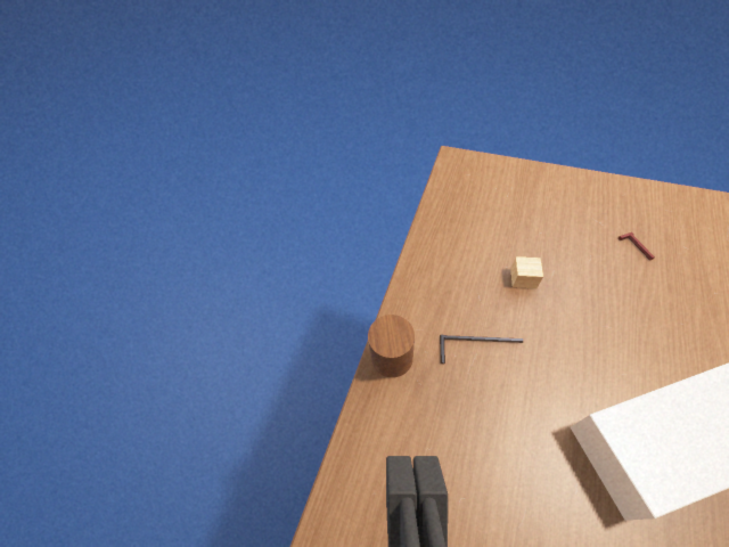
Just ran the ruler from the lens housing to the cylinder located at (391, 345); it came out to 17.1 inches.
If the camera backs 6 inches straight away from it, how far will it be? 23.1 inches
